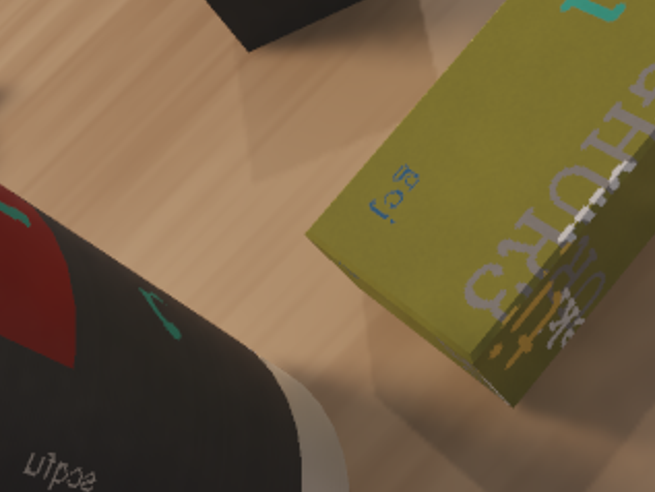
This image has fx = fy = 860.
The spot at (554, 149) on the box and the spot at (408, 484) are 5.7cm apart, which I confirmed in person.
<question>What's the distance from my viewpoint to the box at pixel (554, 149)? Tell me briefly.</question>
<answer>Depth: 12.3cm.</answer>
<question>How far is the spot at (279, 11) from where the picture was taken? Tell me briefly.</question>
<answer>Depth: 18.9cm.</answer>
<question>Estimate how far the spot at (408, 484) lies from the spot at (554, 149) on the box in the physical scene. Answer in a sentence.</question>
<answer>I get 5.7cm.</answer>
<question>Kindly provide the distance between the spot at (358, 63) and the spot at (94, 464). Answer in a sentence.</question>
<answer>I get 11.4cm.</answer>
